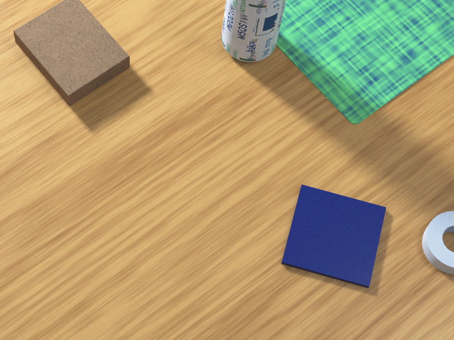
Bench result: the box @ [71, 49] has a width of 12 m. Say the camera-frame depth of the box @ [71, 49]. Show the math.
12 m can't be right, so I'll go by the picture.
Physical size ≈ 11.5 cm
Opposite edges: (42, 13), (102, 85)
Size in the image = √((102 - 42)² + (85 - 13)²) = 94 px
Focal length ≈ 1020 px
Distance = focal length · physical size / size in the image = 1020 · 11.5 / 94 = 124.8 cm
